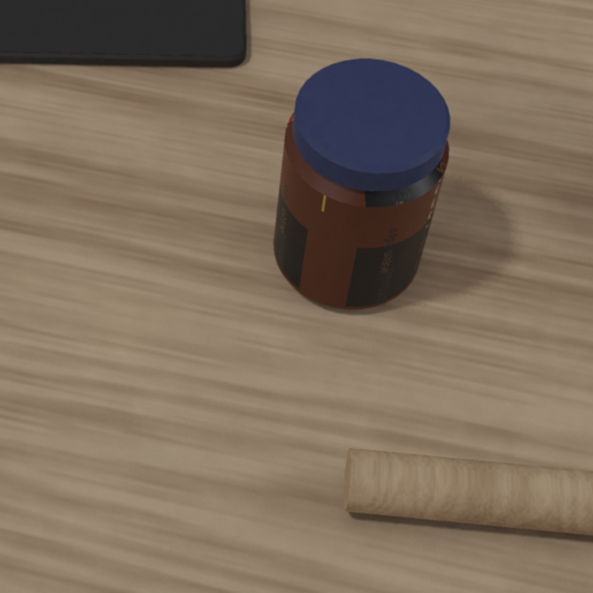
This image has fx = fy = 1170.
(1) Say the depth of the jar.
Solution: 465 millimeters.
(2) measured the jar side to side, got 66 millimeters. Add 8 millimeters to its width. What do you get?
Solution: 74 millimeters.
